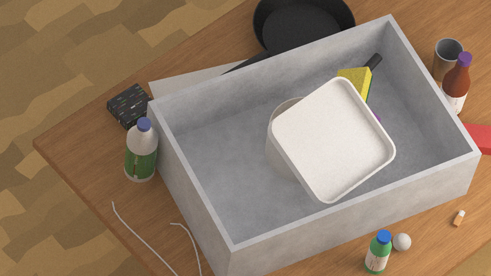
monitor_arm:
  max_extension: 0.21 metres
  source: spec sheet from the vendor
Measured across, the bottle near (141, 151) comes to 0.07 metres.
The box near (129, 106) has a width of 0.09 metres.
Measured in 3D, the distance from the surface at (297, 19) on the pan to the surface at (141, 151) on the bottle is 0.6 metres.
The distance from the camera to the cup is 4.28 metres.
